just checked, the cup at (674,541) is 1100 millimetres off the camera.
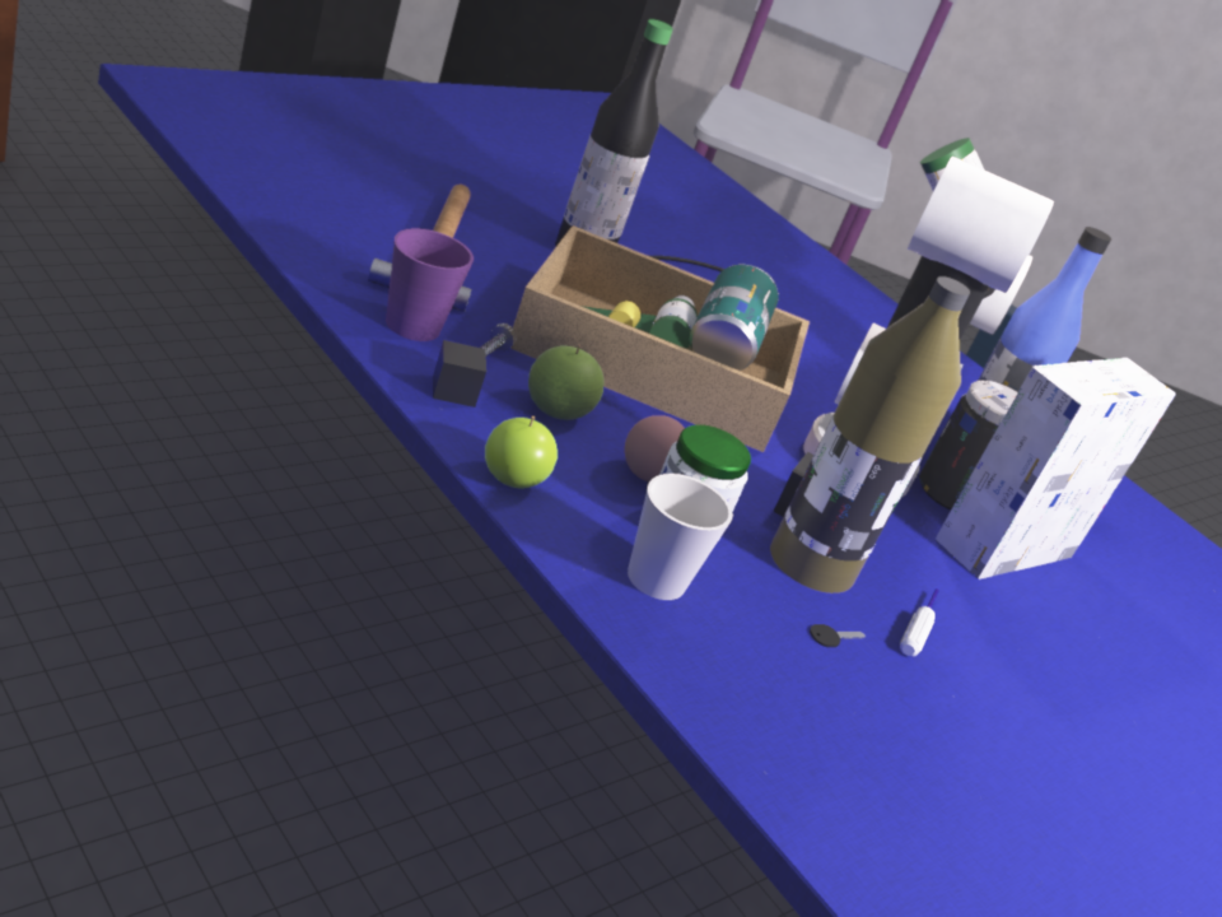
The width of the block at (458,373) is 45 millimetres.
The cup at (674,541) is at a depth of 1100 millimetres.
